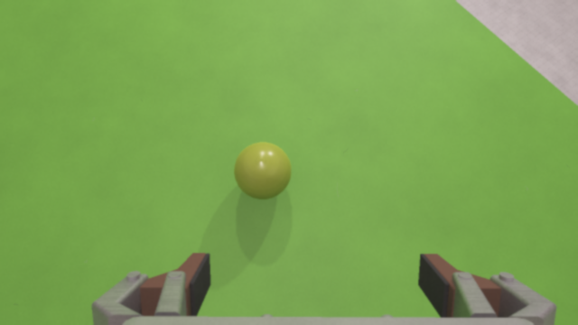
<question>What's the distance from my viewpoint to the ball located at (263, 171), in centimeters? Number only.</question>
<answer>22</answer>
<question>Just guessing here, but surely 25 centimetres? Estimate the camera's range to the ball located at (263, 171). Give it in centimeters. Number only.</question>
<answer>22</answer>
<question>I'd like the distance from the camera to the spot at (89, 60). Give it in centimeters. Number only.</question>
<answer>29.8</answer>
